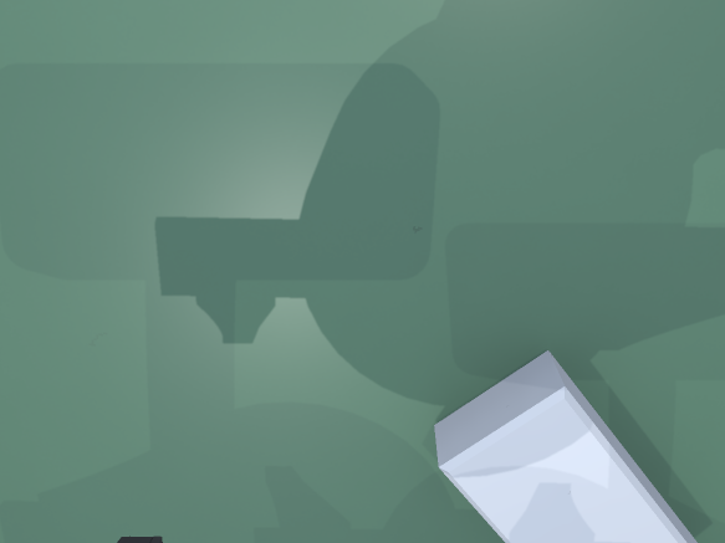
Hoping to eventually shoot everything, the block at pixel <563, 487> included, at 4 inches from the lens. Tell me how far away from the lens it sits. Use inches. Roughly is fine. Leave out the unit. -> 6
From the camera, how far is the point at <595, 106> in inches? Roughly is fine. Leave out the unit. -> 6
